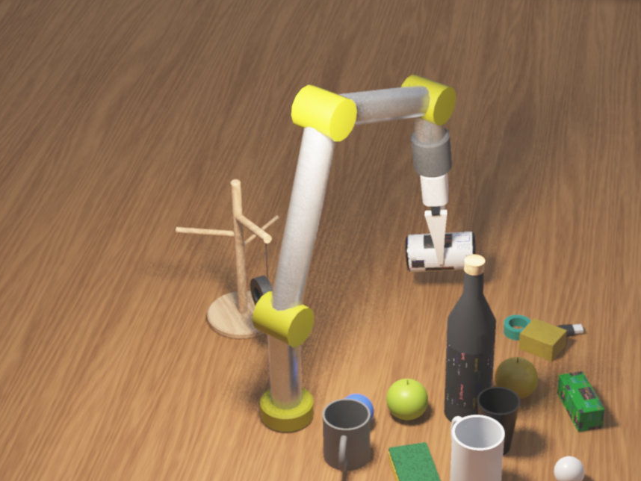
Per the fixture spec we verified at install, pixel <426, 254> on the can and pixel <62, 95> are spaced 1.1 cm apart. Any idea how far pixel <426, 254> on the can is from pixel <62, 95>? 1.1 cm can't be right. It looks like about 1.1 m.
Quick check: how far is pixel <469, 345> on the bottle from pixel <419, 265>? roughly 0.35 m
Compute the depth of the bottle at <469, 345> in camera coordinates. Maybe 2.3 m.
